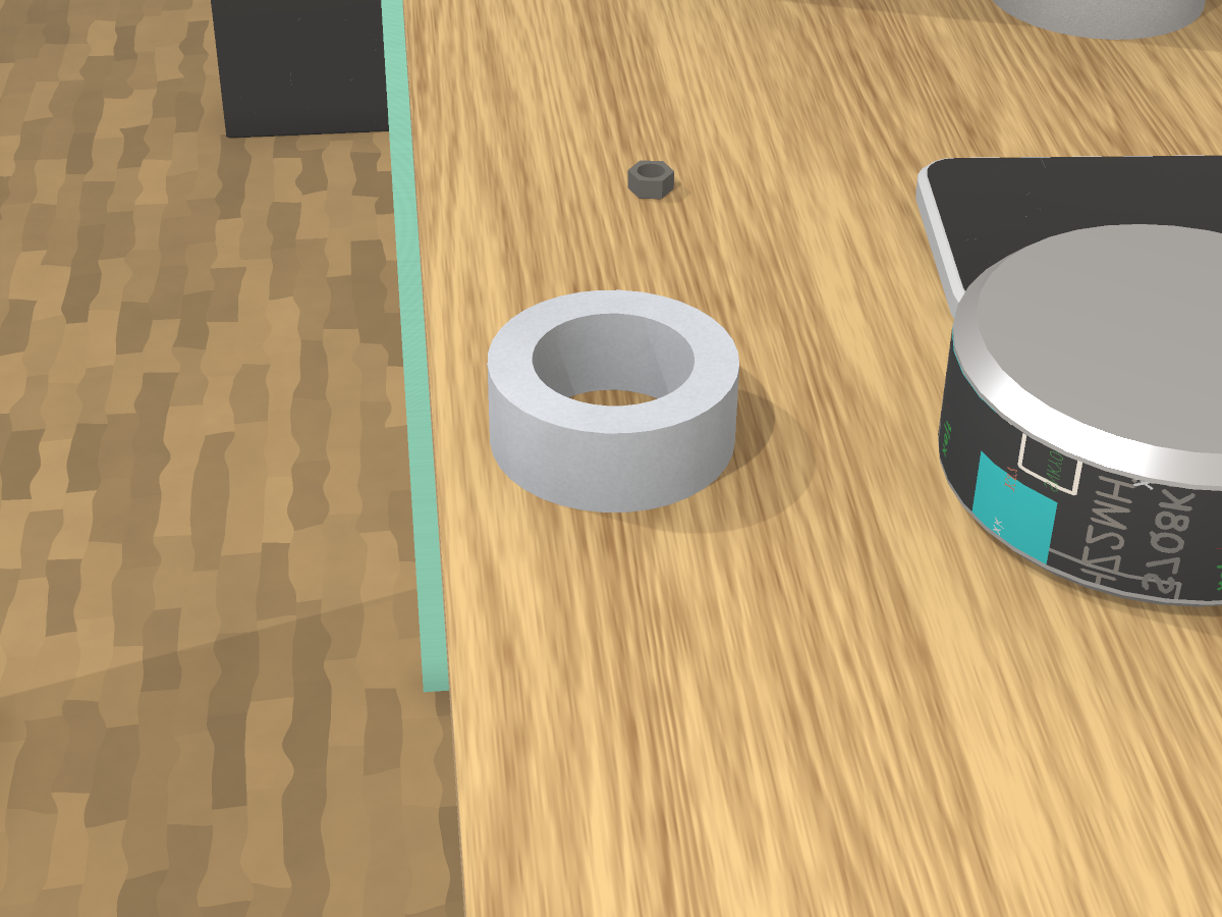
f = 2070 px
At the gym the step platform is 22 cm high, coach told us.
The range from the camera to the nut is 49.1 cm.
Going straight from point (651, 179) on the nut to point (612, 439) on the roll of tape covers 12 cm.
